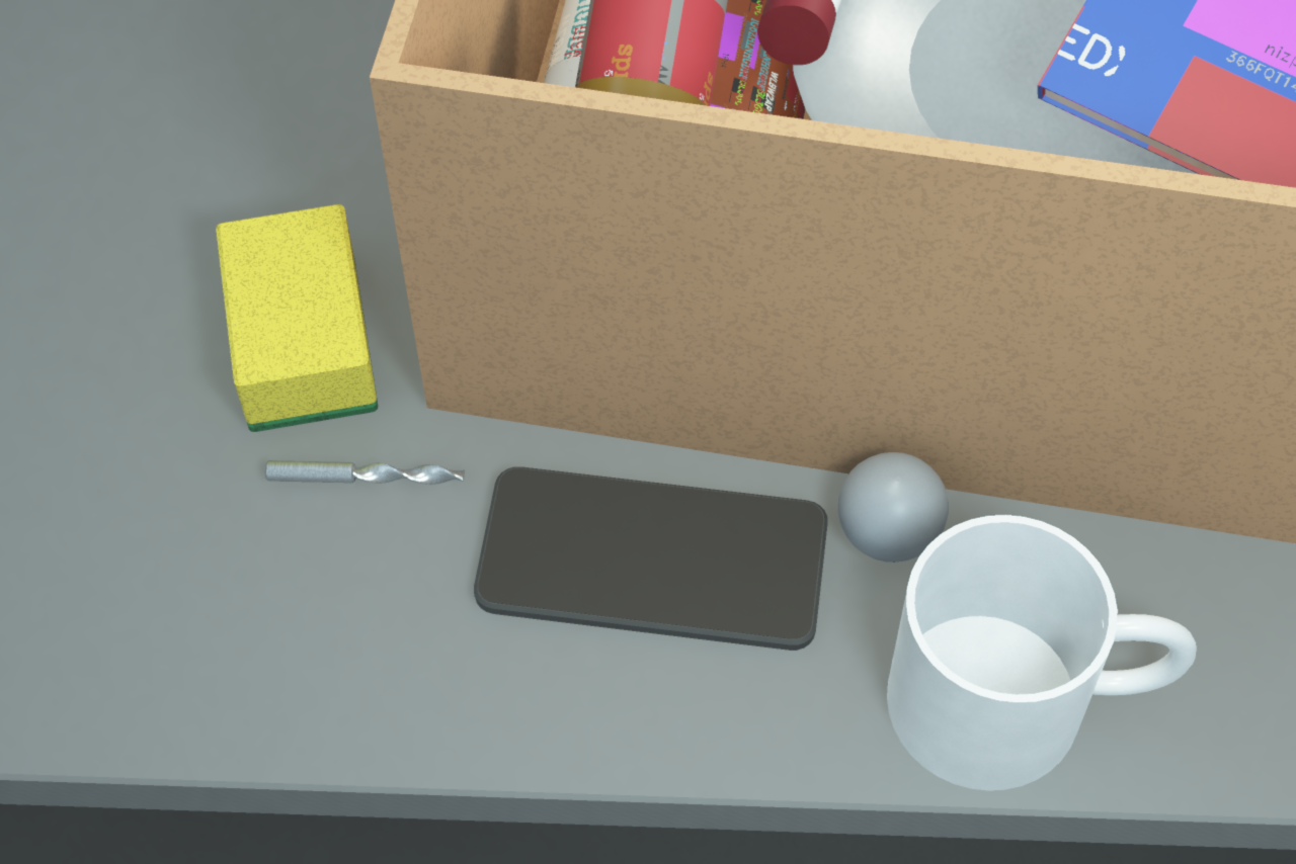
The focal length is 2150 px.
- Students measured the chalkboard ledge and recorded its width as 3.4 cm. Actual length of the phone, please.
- 14.3 cm.
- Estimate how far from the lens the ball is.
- 87.7 cm.
